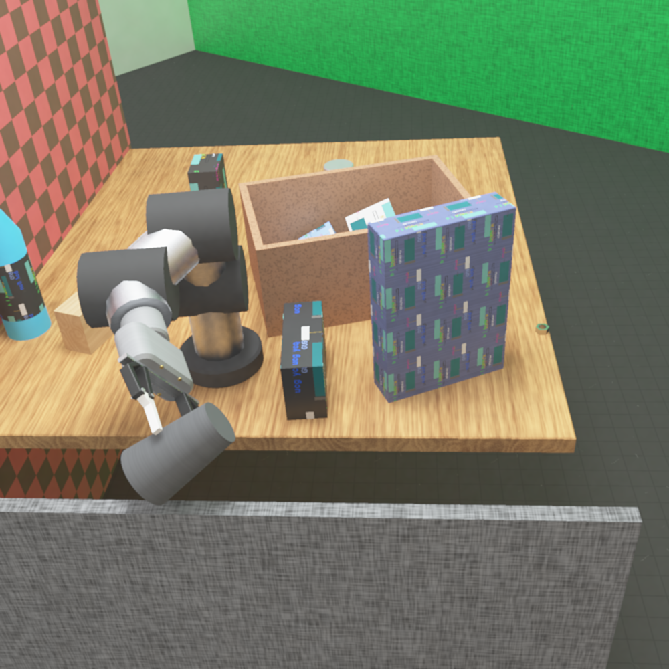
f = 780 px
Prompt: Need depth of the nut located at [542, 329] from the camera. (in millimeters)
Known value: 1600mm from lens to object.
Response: 1600

